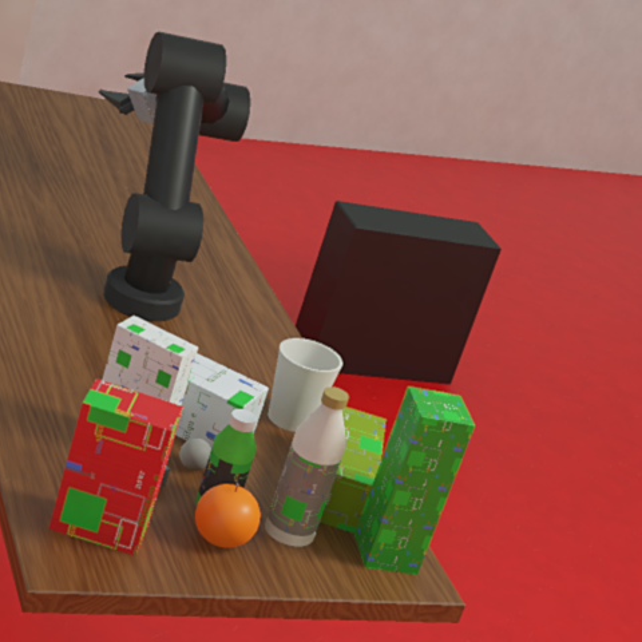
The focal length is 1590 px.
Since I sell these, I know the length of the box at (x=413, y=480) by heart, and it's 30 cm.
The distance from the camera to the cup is 278 cm.
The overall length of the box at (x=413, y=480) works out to 30 cm.
